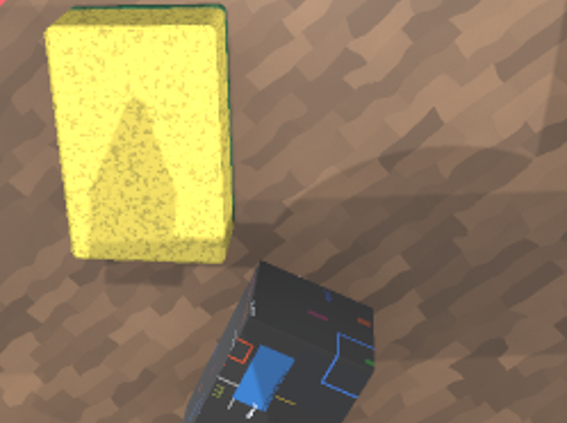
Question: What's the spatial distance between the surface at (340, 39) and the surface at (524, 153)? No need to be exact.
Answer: 9 cm.

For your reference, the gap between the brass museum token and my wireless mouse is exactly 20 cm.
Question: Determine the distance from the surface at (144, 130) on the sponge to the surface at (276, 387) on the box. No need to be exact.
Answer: 12 cm.

